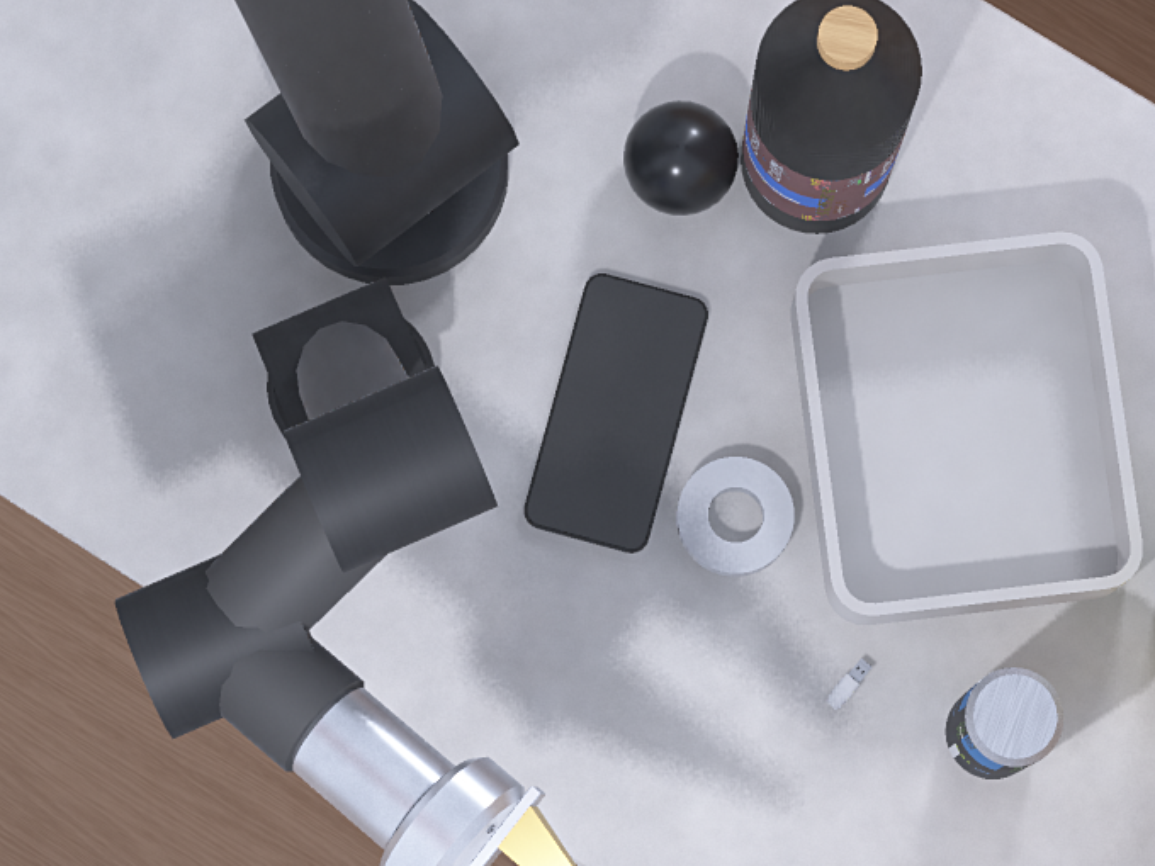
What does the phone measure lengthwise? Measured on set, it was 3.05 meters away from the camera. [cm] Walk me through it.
Depth = 305.0 cm (as stated)
Edges: (582, 539), (649, 286)
Size in pixels = √((649 − 582)² + (539 − 286)²) = 262 px
Focal length ≈ 4000 px
Real size = depth × size in pixels / focal length = 305.0 × 262 / 4000 = 20.0 cm
